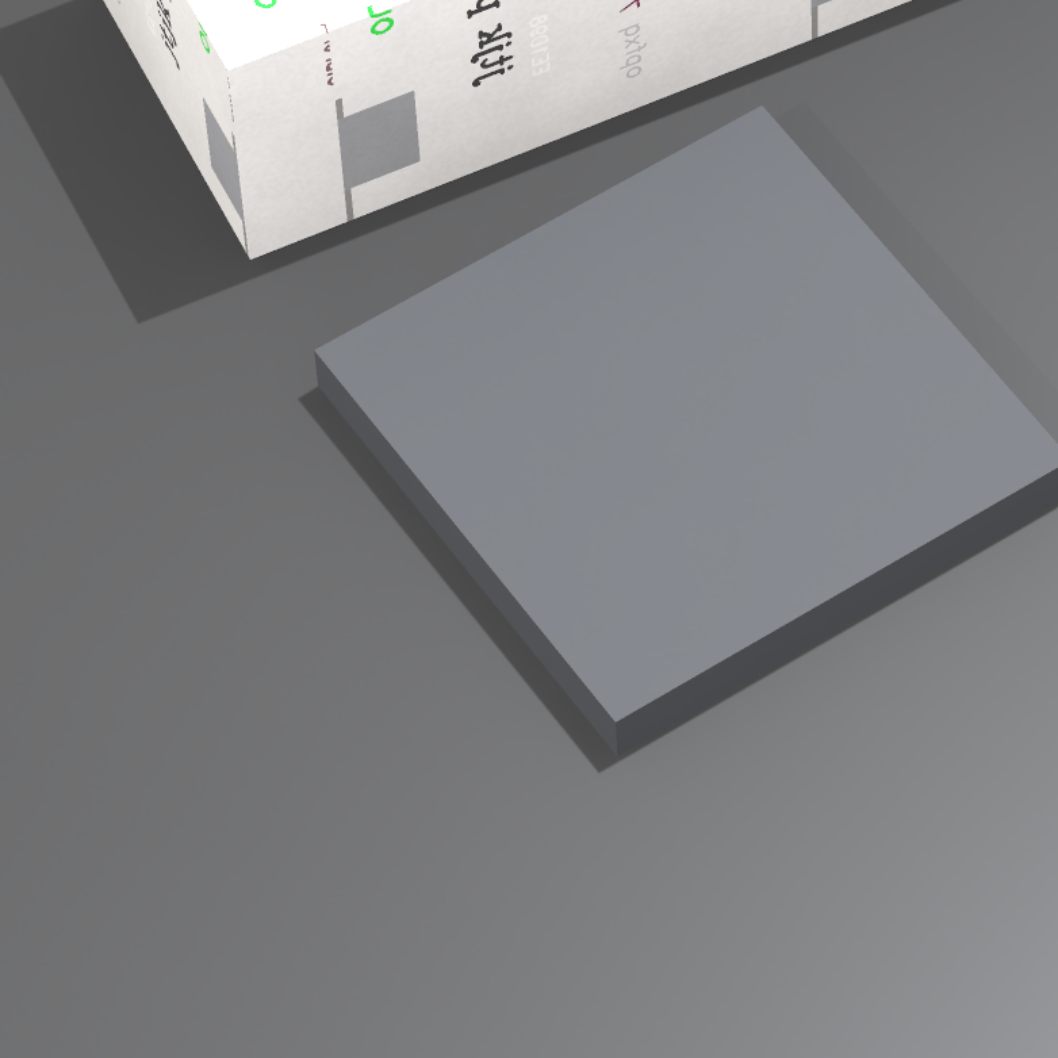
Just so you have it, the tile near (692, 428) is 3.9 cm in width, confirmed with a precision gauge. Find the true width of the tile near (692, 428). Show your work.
Actual size ≈ 3.9 cm, as given
Answer: 3.9 cm
